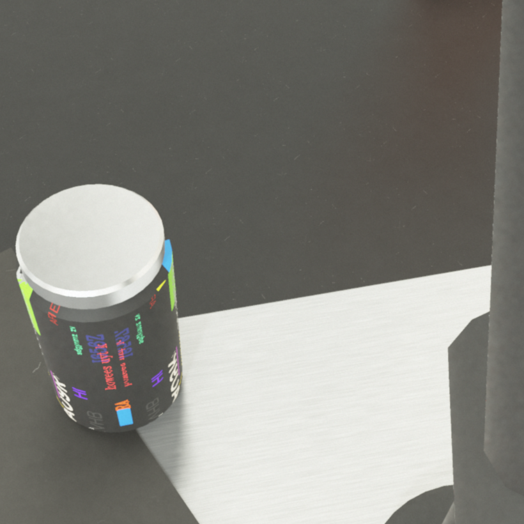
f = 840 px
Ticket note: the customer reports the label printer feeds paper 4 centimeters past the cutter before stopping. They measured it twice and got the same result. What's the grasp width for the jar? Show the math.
Distance from the camera: about 47.8 cm
Edge pixels: (35, 330), (175, 284)
Apparent span = sqrt((175 - 35)^2 + (330 - 284)^2) = 147 px
Physical span = distance from the camera * apparent span / focal length = 47.8 * 147 / 840 = 8.4 cm
